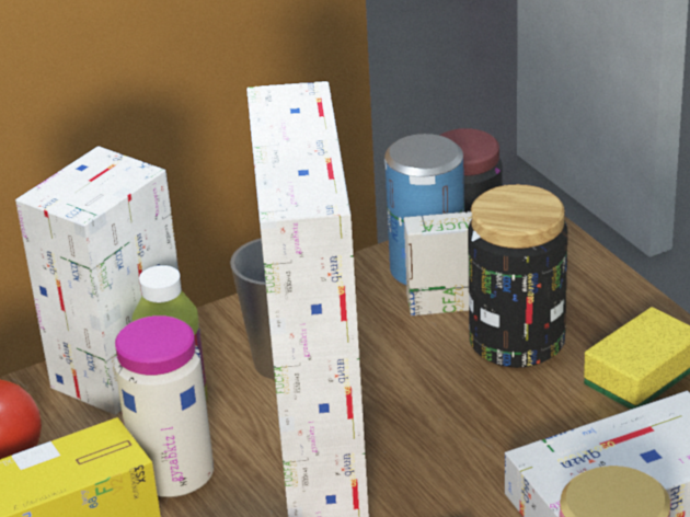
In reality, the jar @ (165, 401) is 6 centimeters wide.
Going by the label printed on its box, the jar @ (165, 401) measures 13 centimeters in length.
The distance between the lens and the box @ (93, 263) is 133 centimeters.
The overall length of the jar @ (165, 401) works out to 13 centimeters.
